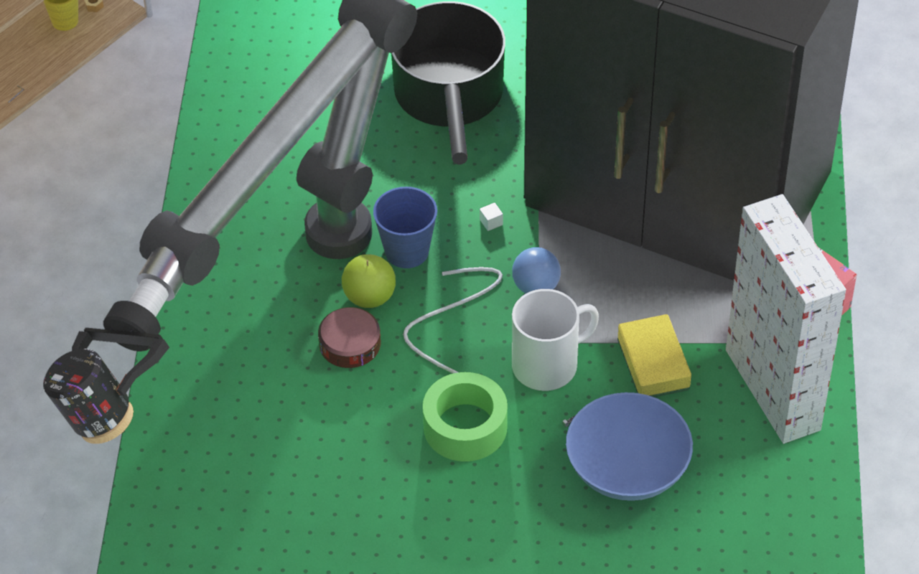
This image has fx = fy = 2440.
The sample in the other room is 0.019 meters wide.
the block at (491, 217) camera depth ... 3.5 meters
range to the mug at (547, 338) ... 3.4 meters
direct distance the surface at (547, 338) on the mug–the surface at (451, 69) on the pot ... 0.5 meters
